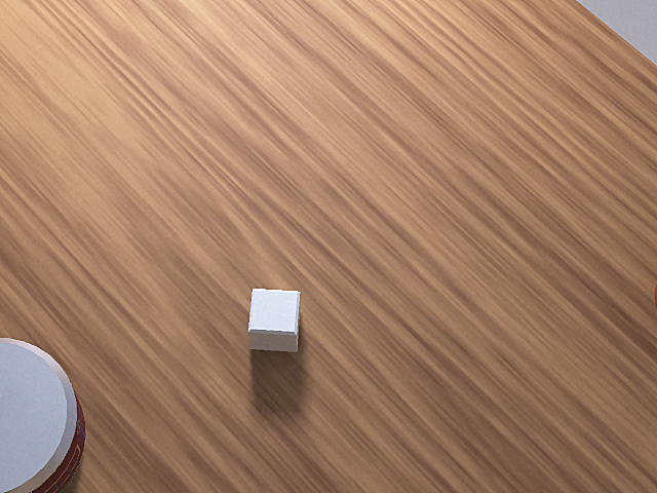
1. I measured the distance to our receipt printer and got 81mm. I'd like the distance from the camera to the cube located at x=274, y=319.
627mm
